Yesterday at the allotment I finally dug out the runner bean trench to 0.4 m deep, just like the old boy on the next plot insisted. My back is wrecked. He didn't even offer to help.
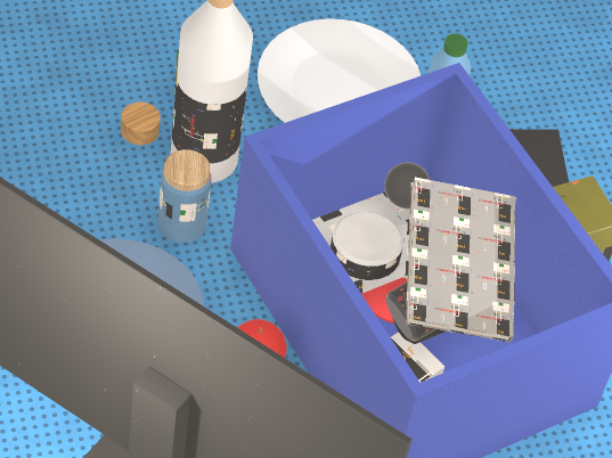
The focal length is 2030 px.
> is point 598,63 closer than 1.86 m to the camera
No.
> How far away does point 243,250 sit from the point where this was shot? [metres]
That's 2.52 m.
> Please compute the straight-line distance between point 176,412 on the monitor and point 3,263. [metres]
Close to 0.25 m.
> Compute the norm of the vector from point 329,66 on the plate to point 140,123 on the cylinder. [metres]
About 0.29 m apart.
